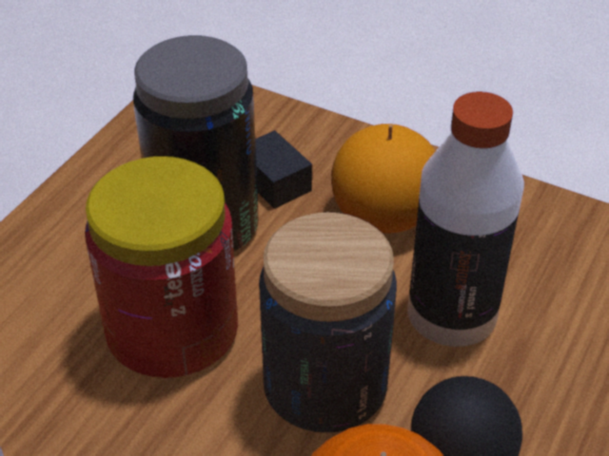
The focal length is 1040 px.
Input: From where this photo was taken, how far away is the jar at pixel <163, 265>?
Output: approx. 529 millimetres
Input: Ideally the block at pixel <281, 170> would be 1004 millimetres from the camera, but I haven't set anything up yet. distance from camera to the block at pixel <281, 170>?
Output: approx. 684 millimetres
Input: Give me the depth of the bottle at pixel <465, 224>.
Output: approx. 540 millimetres
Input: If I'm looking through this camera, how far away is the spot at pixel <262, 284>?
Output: approx. 523 millimetres
